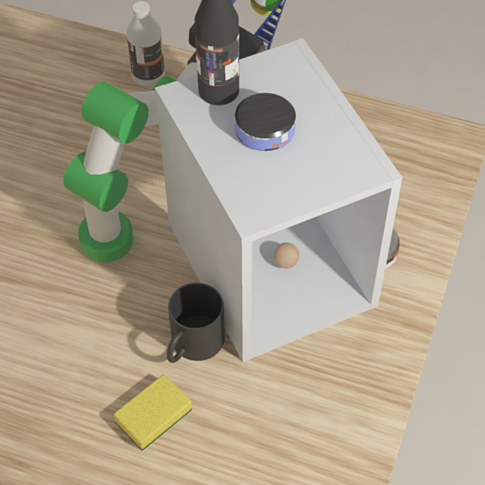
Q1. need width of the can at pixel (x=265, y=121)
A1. approximately 8 cm

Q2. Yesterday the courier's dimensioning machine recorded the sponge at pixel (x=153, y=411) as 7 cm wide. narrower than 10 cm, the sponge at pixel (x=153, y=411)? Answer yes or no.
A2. yes

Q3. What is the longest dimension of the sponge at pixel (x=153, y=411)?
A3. approximately 10 cm

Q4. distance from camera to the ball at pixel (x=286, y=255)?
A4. approximately 171 cm

